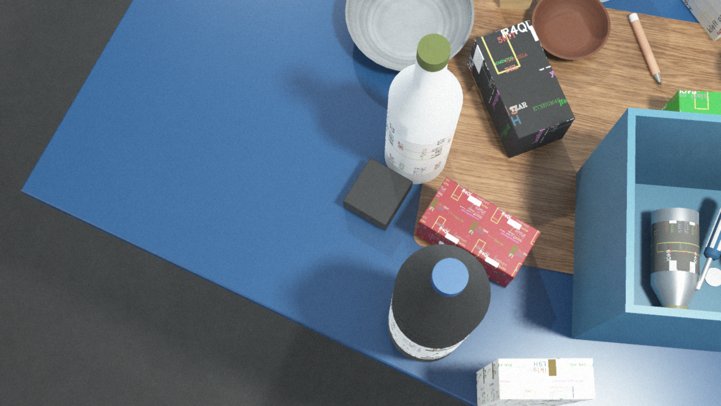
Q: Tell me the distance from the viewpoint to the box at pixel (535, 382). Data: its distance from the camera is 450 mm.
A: 450 mm.
